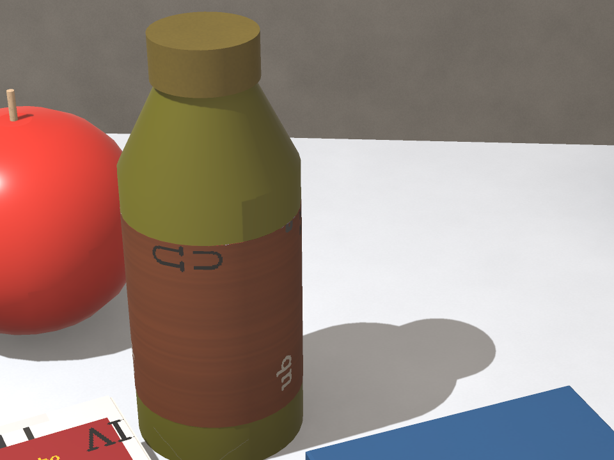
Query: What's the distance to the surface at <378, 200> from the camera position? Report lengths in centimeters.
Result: Approx. 52.2 centimetres.
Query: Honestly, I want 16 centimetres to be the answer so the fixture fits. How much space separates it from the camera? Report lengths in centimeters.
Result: Approx. 52.2 centimetres.
